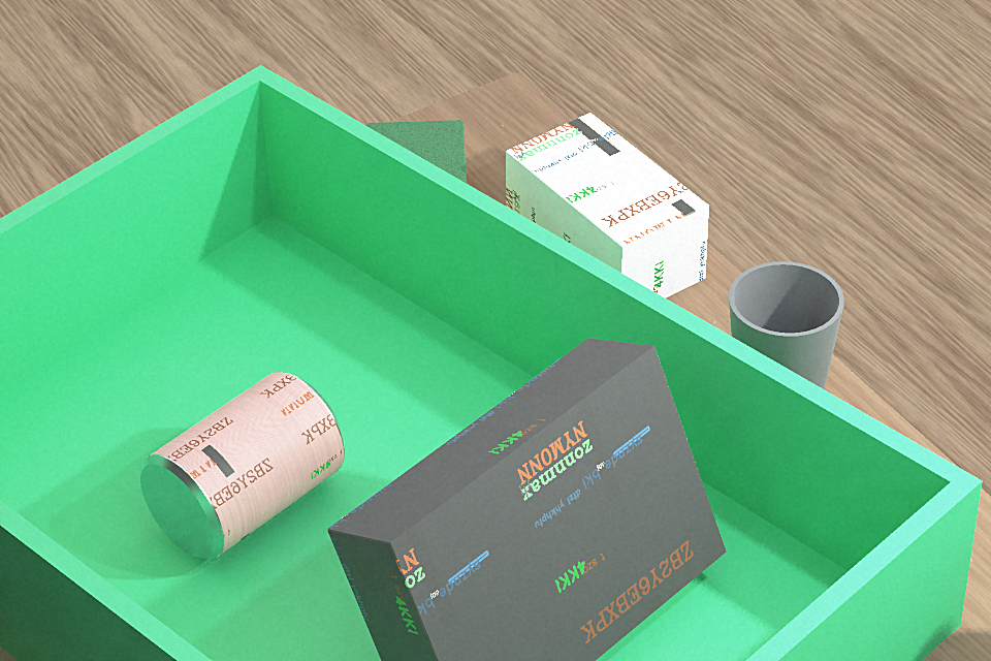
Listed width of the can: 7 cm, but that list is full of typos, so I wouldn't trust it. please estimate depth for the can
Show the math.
True size ~ 7.2 cm
Edges: (209, 415), (277, 513)
Size in pixels = sqrt((277 - 209)**2 + (513 - 415)**2) = 119 px
Focal length ~ 2670 px
Distance from the camera = focal length * true size / size in pixels = 2670 * 7.2 / 119 = 161.5 cm
